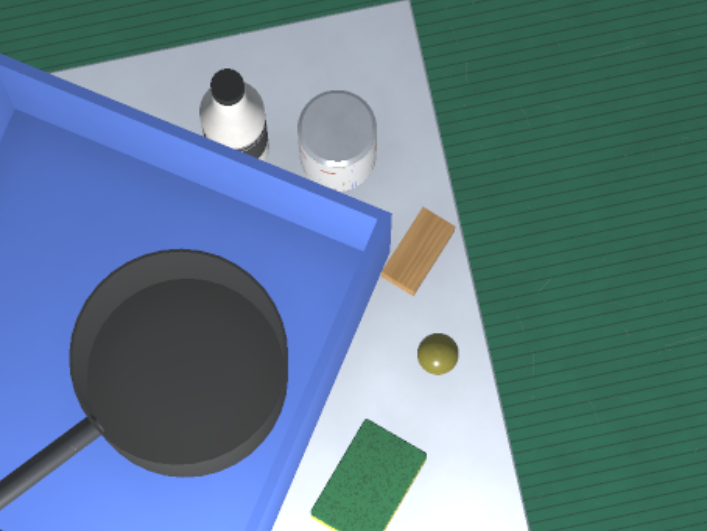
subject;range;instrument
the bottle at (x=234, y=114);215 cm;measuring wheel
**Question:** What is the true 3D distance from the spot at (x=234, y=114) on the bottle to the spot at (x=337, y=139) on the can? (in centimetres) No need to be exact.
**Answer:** 10 cm

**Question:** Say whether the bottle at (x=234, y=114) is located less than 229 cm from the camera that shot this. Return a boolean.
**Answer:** true

